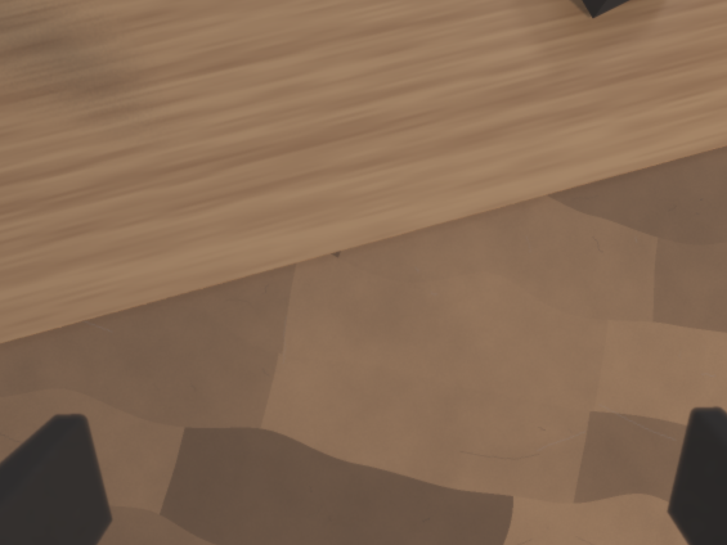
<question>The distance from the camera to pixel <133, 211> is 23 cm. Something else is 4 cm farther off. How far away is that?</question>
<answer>27 cm.</answer>
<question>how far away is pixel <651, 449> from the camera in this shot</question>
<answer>22 cm.</answer>
